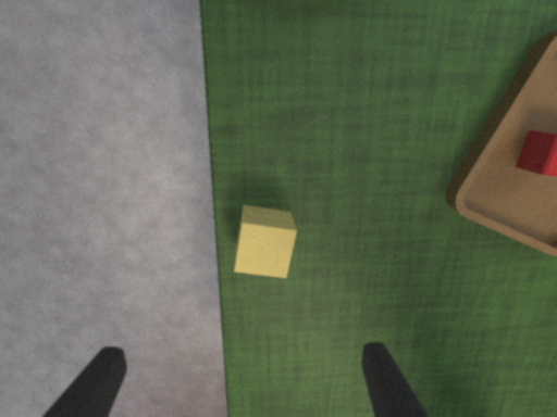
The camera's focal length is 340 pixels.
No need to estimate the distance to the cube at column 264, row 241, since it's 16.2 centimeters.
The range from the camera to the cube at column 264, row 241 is 16.2 centimeters.
